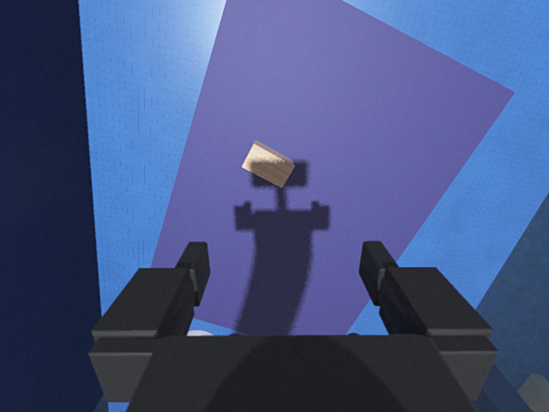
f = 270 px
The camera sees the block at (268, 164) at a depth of 372 mm.
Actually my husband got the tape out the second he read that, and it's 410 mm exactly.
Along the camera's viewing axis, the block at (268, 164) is 410 mm out.
